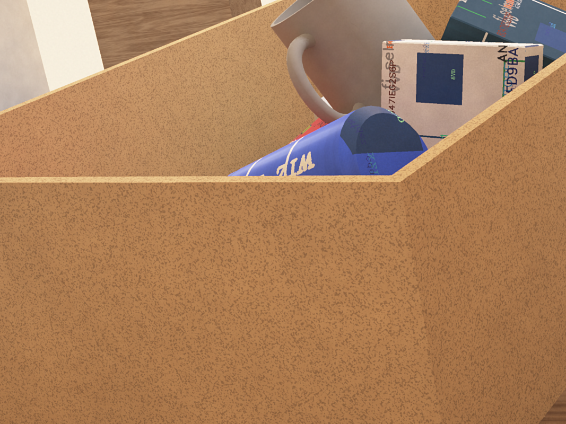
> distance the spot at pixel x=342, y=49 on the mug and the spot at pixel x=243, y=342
9.9 inches
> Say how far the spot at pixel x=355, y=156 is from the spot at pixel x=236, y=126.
19.6 inches
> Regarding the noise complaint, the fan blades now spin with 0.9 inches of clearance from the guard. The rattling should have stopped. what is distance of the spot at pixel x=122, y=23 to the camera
141 inches
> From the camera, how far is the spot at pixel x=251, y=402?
24.2 inches
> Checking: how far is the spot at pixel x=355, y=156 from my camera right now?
23.1 inches
